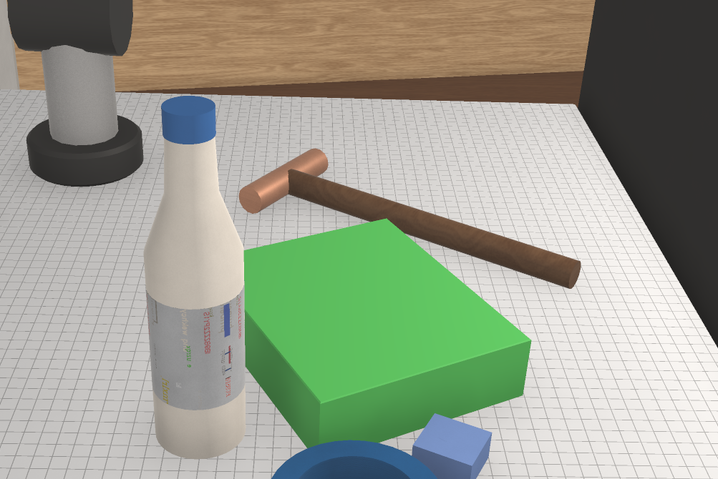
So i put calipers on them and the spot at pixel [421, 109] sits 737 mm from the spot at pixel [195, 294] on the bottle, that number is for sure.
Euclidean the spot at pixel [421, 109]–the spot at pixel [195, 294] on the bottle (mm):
737
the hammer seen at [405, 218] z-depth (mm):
1039
